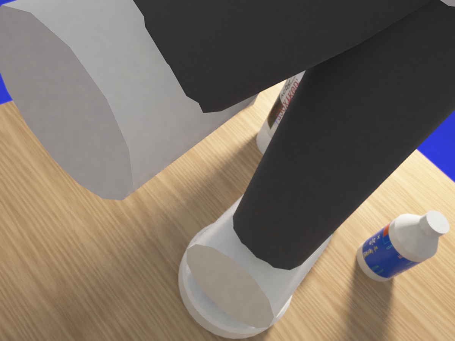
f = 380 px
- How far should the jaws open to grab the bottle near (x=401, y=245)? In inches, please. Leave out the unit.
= 2.4
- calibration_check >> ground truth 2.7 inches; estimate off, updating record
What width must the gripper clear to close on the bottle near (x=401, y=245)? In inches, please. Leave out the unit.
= 2.7
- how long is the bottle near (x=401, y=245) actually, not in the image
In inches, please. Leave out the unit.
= 6
